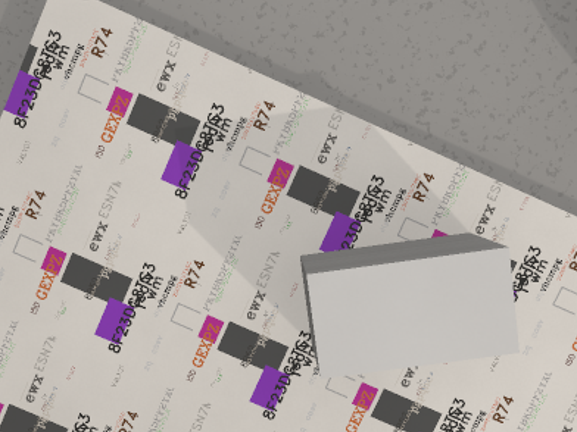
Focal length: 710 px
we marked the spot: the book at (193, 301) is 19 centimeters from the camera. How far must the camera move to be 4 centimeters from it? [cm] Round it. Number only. 15
